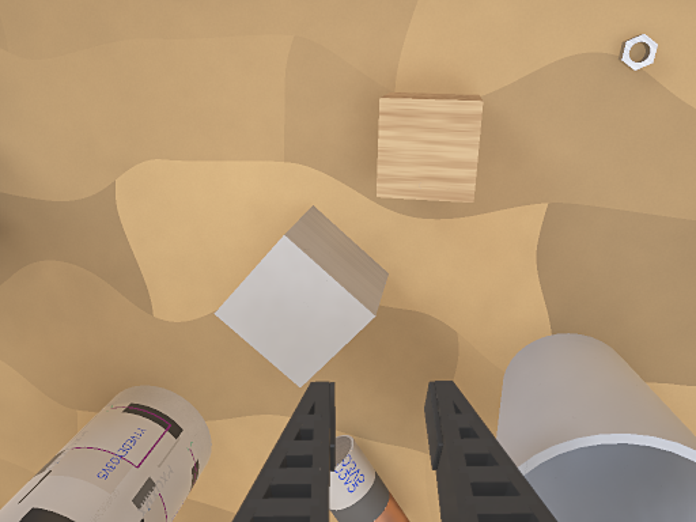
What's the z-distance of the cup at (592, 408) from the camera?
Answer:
It's roughly 16.2 cm from the lens.
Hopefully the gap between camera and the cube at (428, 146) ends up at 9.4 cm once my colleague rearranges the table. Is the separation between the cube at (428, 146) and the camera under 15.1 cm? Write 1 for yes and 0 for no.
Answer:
0
